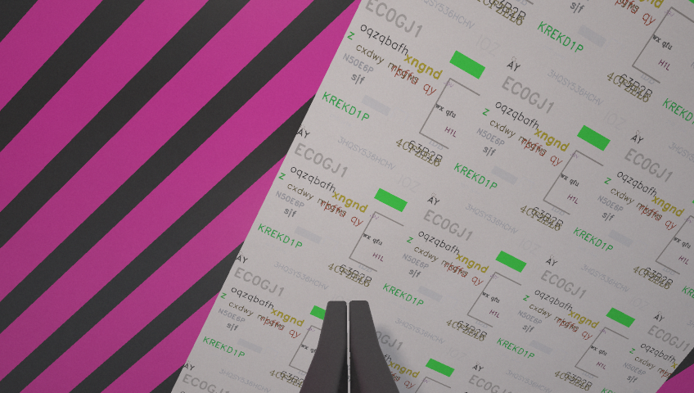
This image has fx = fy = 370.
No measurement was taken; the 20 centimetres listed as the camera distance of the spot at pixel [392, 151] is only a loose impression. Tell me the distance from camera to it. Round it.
Roughly 15 centimetres.
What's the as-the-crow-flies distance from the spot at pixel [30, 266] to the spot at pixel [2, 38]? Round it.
Roughly 9 centimetres.
